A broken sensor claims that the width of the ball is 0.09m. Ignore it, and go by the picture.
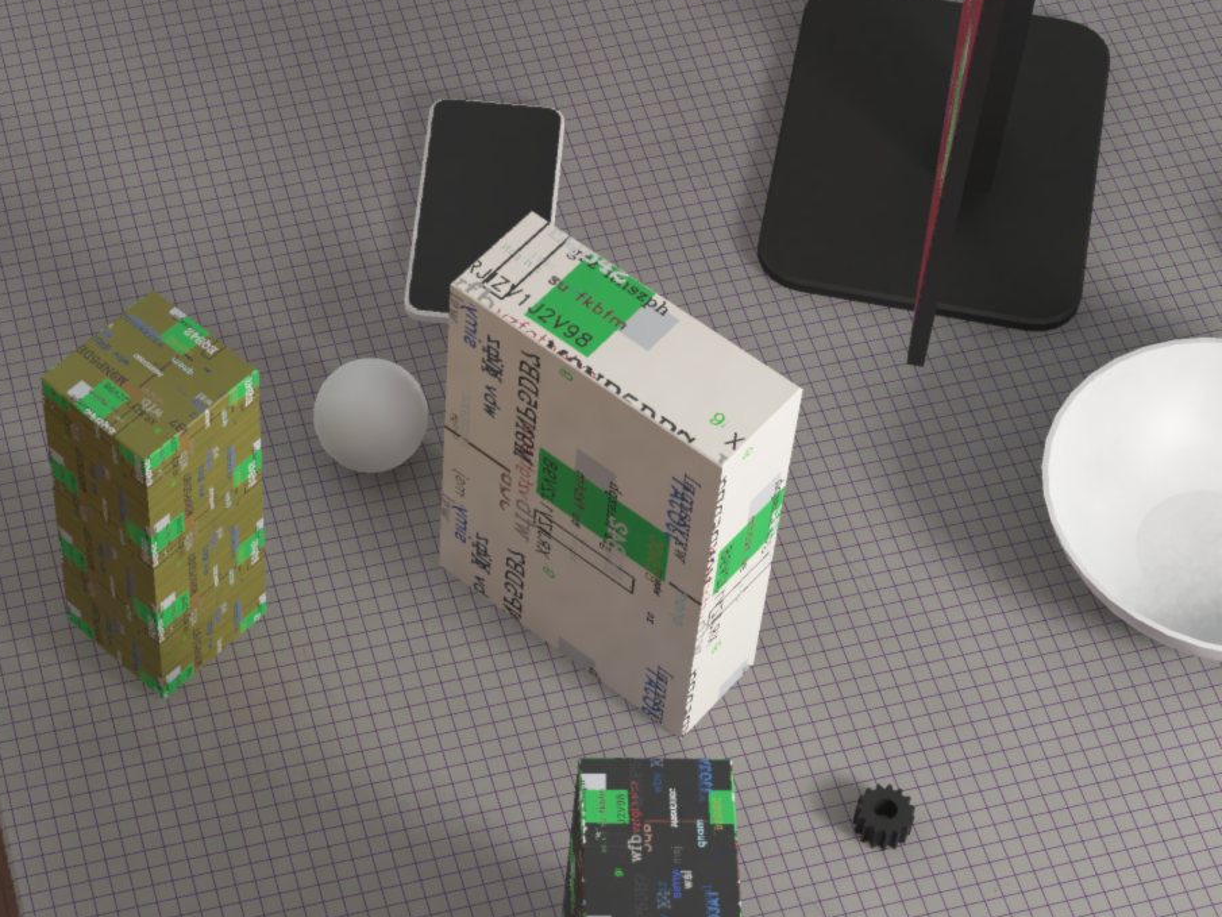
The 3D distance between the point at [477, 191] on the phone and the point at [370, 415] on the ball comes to 0.19m.
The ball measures 0.06m across.
